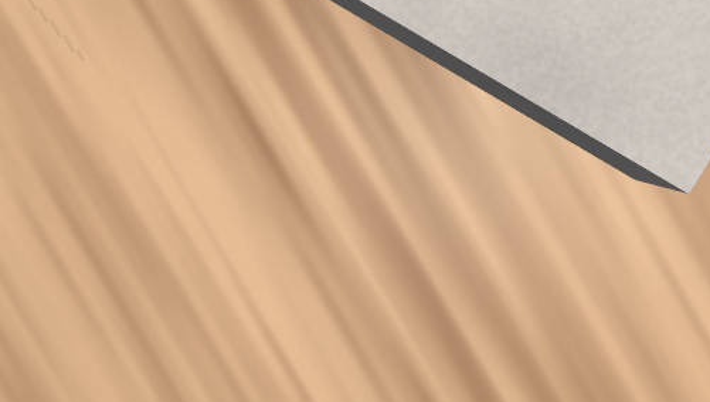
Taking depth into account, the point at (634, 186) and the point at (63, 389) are 100 mm apart.
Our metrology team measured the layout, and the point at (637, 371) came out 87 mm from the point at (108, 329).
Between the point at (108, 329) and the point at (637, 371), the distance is 87 mm.
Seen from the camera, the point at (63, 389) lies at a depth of 127 mm.
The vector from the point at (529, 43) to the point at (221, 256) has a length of 64 mm.
